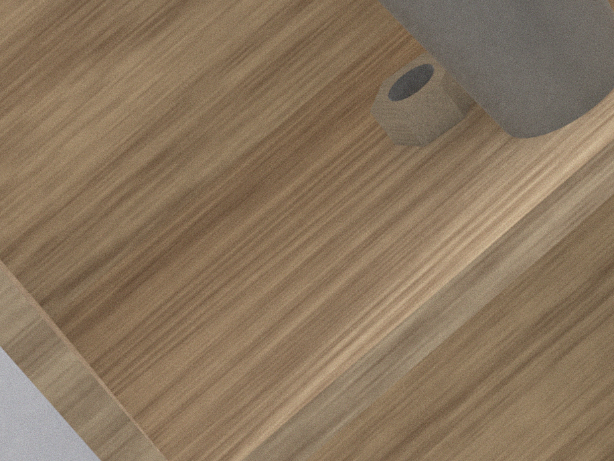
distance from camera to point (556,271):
1109 mm
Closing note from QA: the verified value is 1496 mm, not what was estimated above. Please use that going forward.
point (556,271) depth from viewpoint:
1496 mm
